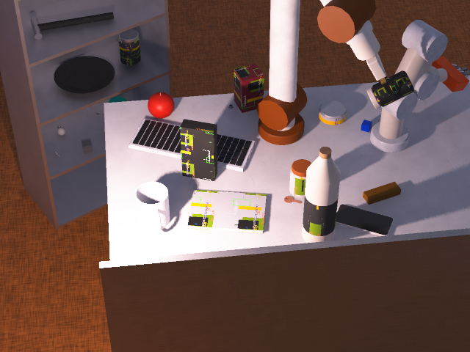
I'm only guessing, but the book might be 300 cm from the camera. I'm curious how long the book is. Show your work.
Depth: about 272.5 cm
Edge pixels: (190, 209), (264, 214)
Size in the image = sqrt((264 - 190)^2 + (214 - 209)^2) = 74 px
Focal length: about 980 px
Physical size = depth * size in the image / focal length = 272.5 * 74 / 980 = 20.6 cm
